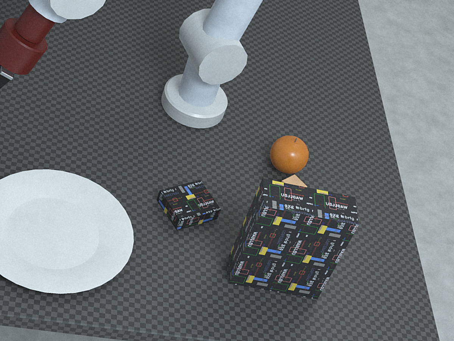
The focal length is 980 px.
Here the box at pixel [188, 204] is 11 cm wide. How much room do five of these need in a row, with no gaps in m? 0.55 m
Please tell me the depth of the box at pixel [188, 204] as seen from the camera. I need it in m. 2.09 m
